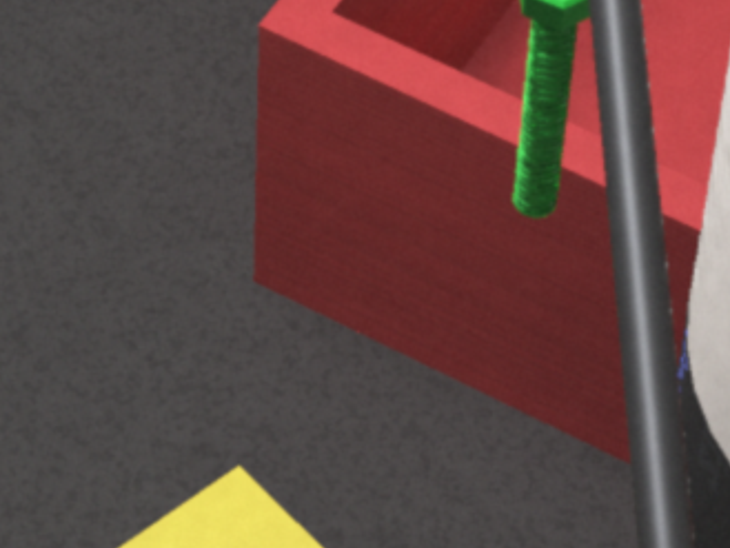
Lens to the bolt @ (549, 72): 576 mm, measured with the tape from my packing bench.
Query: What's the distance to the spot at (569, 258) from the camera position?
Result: 968 mm
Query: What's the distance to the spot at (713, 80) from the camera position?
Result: 1092 mm
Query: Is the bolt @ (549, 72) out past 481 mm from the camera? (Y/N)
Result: Y
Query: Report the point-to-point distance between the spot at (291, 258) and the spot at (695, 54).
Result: 141 mm
